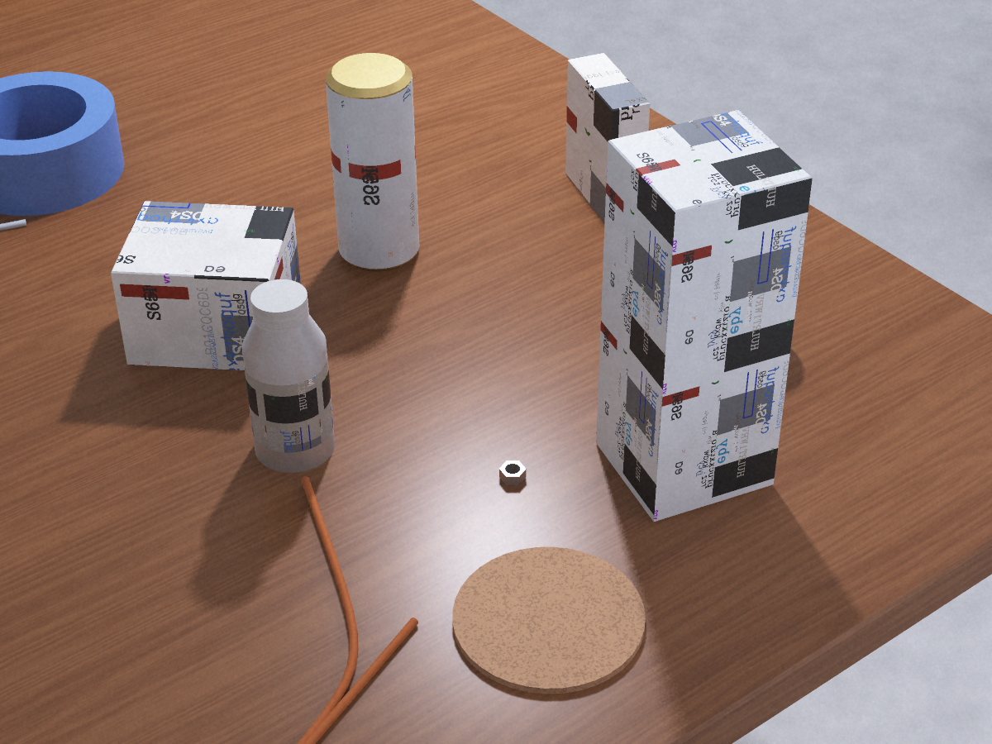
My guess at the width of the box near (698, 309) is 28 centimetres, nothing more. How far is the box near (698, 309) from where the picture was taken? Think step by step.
Actual size: about 10.3 cm
Edge pixels: (601, 312), (793, 319)
Apparent size = sqrt((793 - 601)^2 + (319 - 312)^2) = 192 px
Focal length: about 1710 px
Distance = focal length * actual size / apparent size = 1710 * 10.3 / 192 = 91.7 cm
